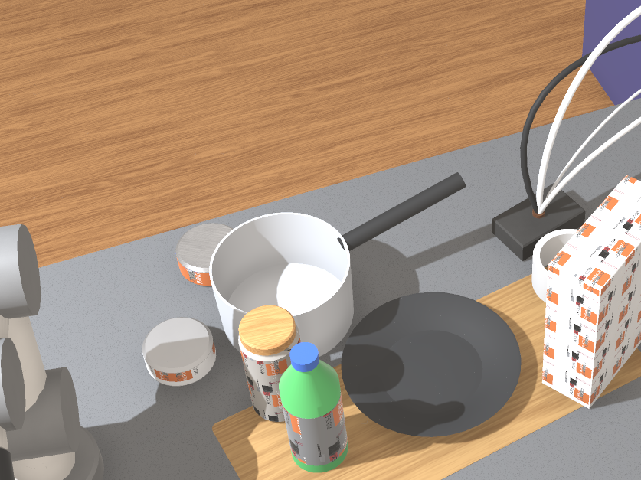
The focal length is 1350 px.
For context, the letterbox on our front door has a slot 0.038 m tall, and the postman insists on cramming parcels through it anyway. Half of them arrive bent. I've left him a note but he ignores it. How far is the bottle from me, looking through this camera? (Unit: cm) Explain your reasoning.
True size ≈ 6.4 cm
Endpoints: (283, 412), (341, 402)
Size in pixels = √((341 − 283)² + (412 − 402)²) = 59 px
Depth = focal length × true size / size in pixels = 1350 × 6.4 / 59 = 146.4 cm
